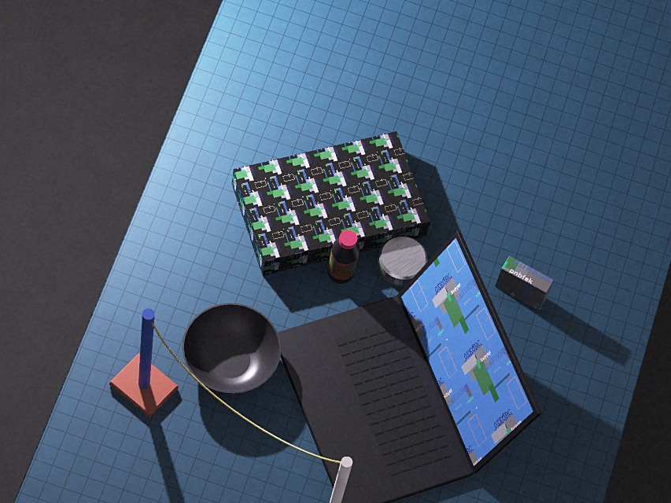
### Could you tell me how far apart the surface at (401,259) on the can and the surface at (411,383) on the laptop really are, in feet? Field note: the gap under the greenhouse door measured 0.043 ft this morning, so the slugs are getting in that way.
Roughly 0.7 ft.

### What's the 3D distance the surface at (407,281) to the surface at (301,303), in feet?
Roughly 0.6 ft.

